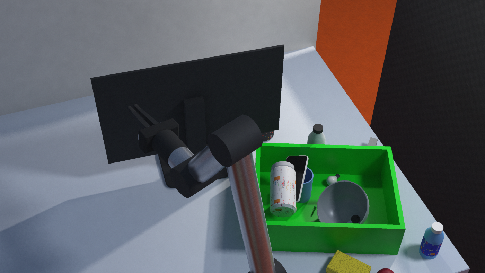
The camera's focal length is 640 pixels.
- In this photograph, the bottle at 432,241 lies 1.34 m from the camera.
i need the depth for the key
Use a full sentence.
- The key has a depth from the camera of 1.42 m.
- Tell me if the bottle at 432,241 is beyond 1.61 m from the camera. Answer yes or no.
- No.
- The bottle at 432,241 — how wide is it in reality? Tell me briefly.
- Measured across, the bottle at 432,241 comes to 0.04 m.
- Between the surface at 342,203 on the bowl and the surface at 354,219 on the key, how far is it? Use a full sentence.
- The 3D distance between the surface at 354,219 on the key and the surface at 342,203 on the bowl comes to 0.05 m.
